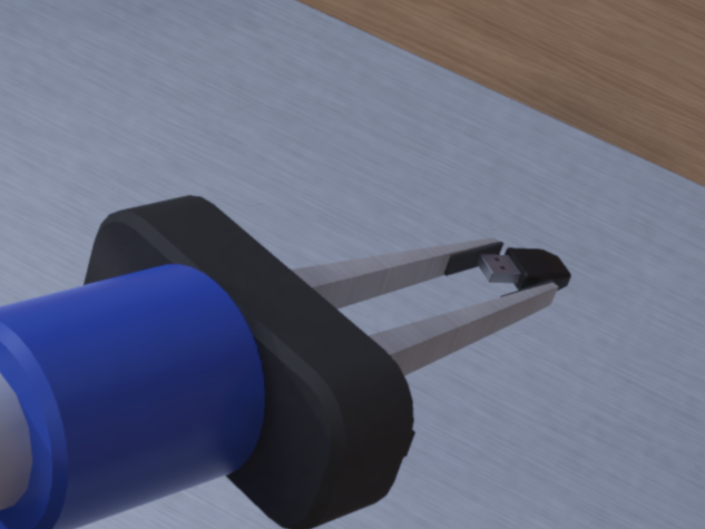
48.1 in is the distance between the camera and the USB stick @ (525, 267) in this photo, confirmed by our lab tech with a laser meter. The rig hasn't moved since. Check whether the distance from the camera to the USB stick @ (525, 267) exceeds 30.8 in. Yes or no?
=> Yes
